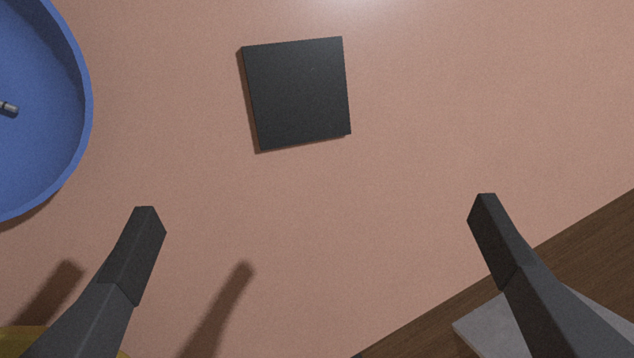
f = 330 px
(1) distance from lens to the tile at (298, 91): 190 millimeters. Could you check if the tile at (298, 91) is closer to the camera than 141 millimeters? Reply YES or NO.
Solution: NO
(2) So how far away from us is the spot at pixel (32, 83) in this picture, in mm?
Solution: 156
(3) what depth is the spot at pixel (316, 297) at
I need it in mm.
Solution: 239
